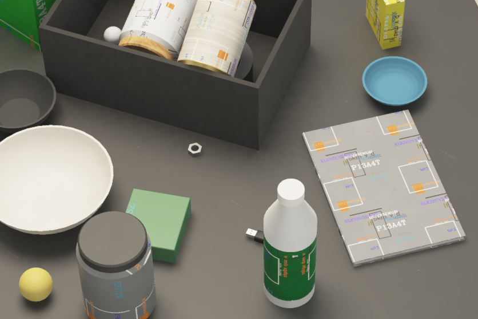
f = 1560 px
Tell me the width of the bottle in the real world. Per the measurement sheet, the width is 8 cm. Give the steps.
Real span: about 8.0 cm (as stated)
No estimate is needed, so the answer is 8.0 cm.
